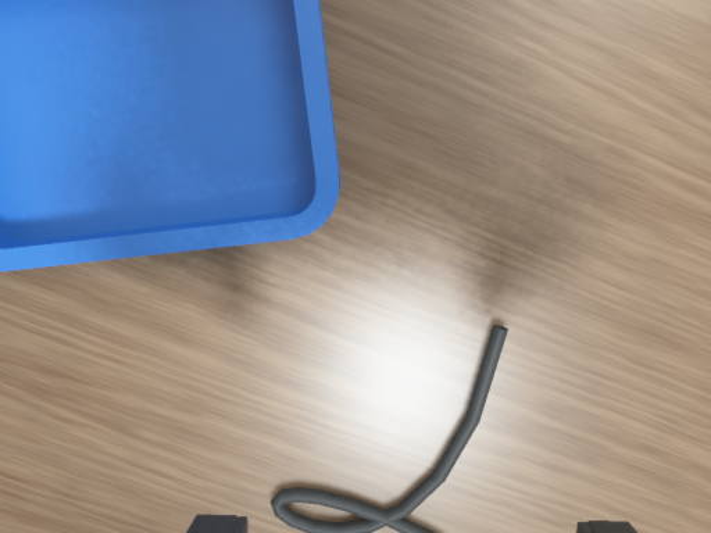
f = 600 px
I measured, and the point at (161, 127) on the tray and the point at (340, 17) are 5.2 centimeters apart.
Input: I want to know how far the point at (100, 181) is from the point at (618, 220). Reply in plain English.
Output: It comes to 13.5 centimeters.
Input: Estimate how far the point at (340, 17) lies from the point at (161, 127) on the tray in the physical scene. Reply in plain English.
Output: 5.2 centimeters, as you mentioned.
